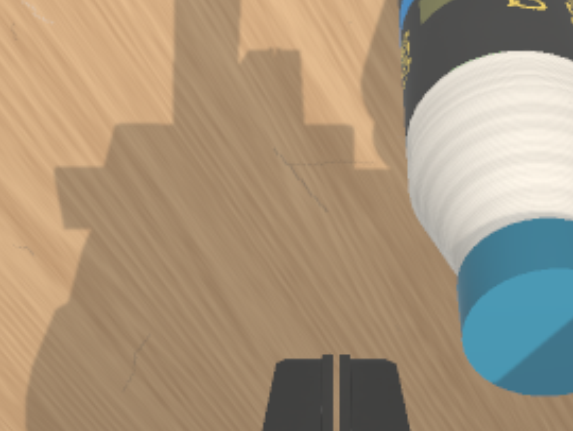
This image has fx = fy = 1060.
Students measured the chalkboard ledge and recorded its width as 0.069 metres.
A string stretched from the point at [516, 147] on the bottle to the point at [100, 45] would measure 0.159 metres.
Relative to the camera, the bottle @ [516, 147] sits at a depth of 0.193 metres.
